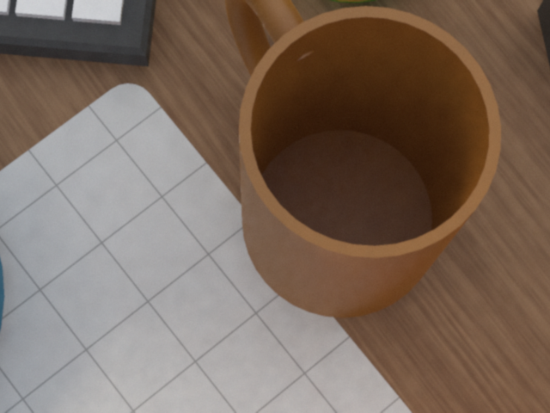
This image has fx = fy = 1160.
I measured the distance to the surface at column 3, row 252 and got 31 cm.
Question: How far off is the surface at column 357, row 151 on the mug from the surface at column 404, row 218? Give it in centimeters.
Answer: 2.2 cm.

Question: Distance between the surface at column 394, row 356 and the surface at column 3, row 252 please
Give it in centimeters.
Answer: 10.7 cm.

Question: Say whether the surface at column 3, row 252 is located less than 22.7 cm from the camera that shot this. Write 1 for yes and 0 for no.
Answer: 0

